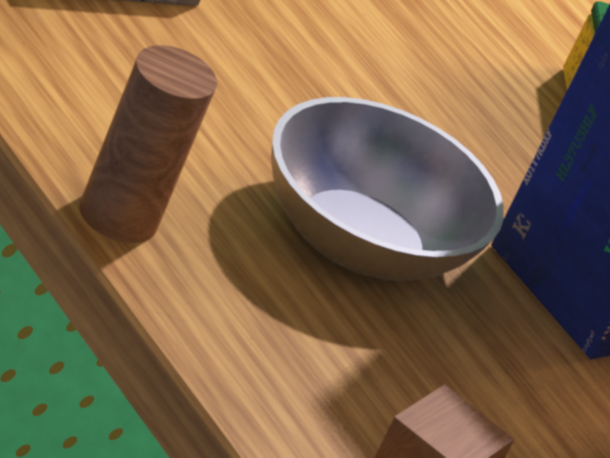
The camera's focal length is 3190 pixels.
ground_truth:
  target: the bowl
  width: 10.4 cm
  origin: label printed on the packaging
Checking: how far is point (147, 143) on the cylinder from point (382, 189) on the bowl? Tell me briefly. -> Straight line: 15.5 cm.
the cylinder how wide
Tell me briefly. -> 3.5 cm
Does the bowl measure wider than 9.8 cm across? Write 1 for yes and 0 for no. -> 1
